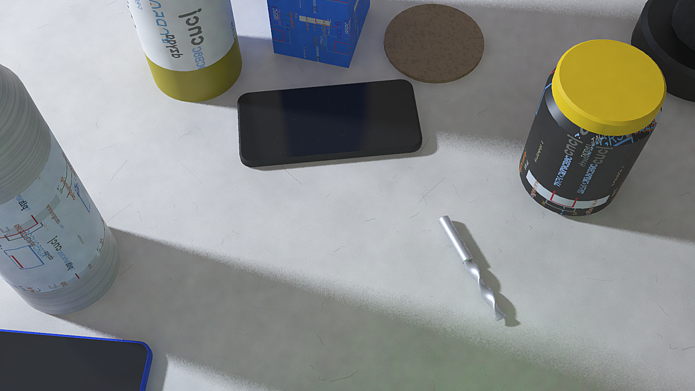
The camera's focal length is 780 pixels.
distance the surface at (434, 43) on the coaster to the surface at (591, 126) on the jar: 21.2 centimeters
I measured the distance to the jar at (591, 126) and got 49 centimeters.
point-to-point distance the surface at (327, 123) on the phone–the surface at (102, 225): 19.3 centimeters
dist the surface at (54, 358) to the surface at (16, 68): 27.1 centimeters
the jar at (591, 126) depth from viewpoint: 49 centimeters
